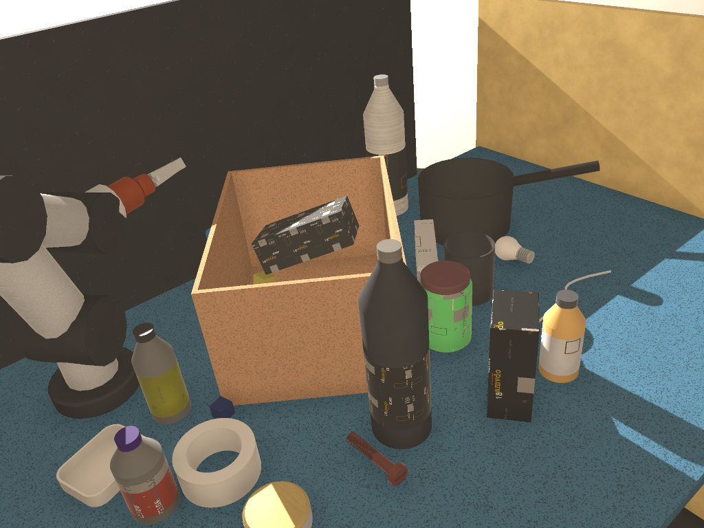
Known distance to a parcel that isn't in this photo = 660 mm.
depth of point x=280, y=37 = 1513 mm
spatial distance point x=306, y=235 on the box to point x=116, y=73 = 615 mm
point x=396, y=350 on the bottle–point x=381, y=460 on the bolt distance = 168 mm
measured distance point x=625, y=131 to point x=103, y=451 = 1204 mm
